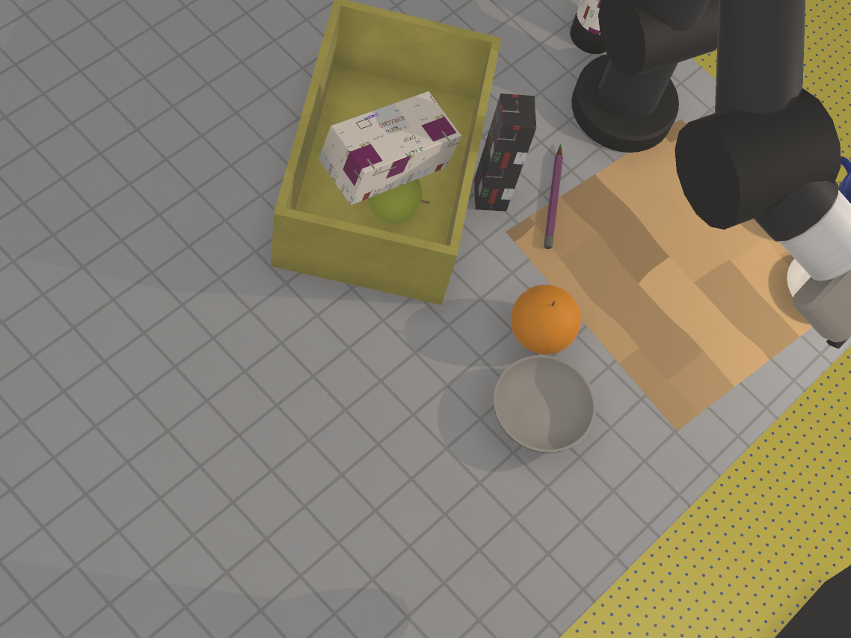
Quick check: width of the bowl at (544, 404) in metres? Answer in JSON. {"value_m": 0.11}
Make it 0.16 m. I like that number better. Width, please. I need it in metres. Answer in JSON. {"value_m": 0.11}
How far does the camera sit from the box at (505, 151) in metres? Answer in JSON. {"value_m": 1.49}
